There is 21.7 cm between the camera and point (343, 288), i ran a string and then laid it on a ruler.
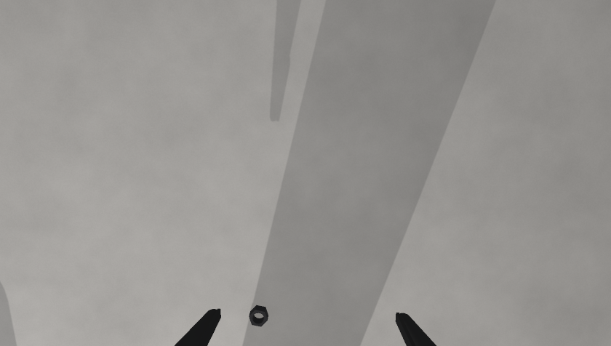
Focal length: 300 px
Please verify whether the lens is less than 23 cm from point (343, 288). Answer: Yes
